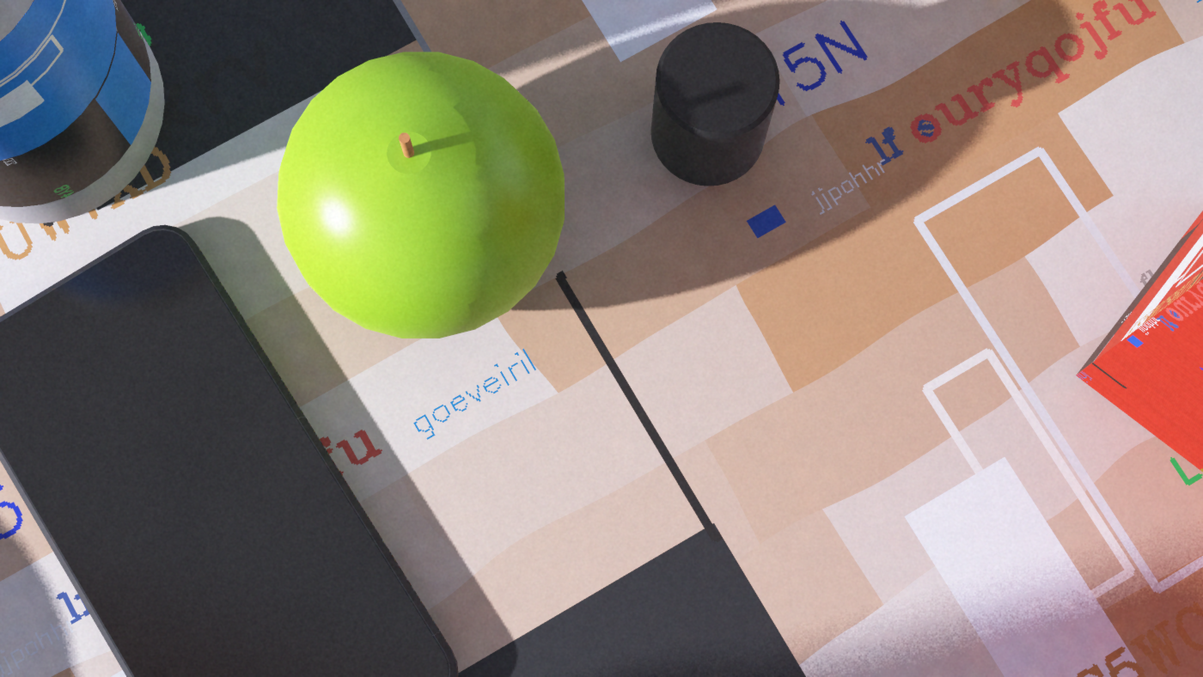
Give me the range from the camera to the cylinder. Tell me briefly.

42.9 cm.

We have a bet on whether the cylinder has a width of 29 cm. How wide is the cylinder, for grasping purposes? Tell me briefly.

Maybe 2.9 cm.

